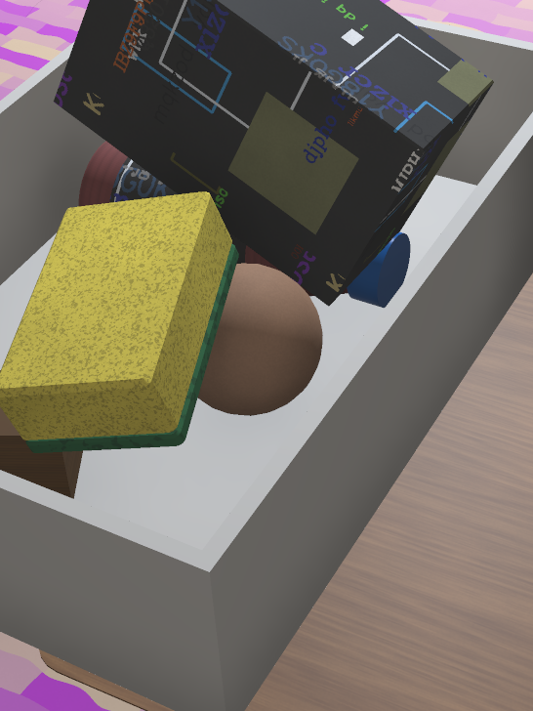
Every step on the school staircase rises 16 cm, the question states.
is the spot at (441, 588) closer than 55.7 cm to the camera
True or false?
true

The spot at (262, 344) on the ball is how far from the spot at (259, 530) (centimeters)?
approx. 10.5 cm

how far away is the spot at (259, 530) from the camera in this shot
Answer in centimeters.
approx. 41.4 cm

